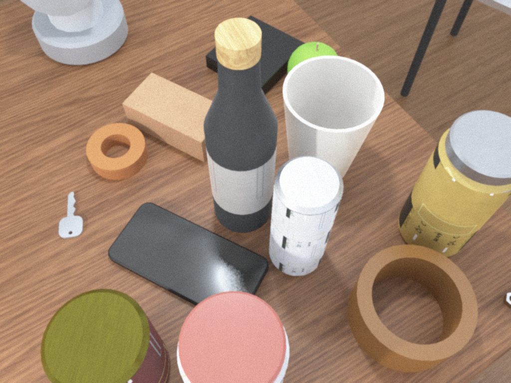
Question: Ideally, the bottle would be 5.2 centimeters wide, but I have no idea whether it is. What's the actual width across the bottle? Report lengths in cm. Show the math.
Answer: Distance from the camera: about 38.3 cm
Endpoints: (203, 125), (277, 125)
Size in pixels = 277 - 203 = 74 px
Focal length: about 490 px
Real size = distance from the camera * size in pixels / focal length = 38.3 * 74 / 490 = 5.8 cm
